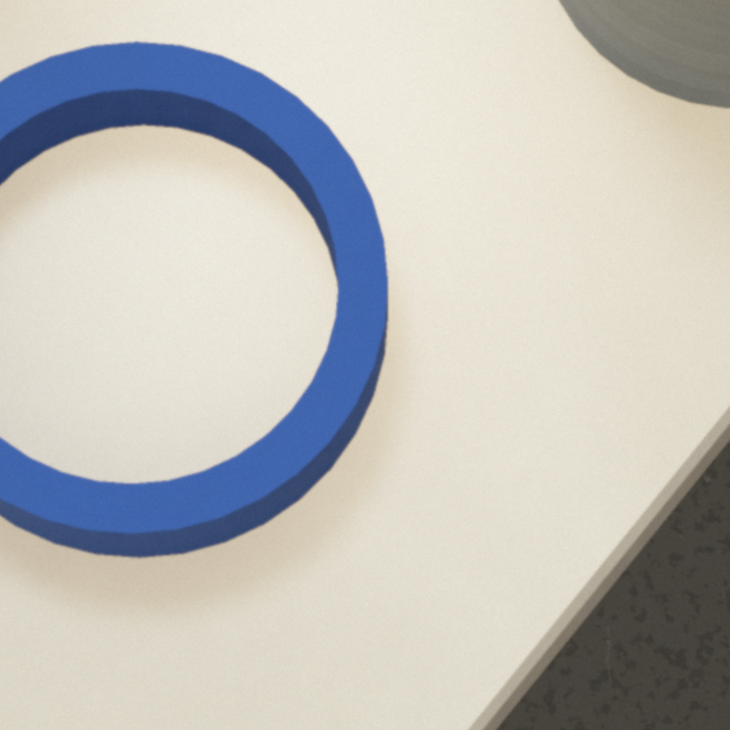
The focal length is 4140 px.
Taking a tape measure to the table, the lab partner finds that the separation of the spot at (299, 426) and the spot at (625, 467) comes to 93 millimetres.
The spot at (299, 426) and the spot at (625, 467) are 93 millimetres apart.
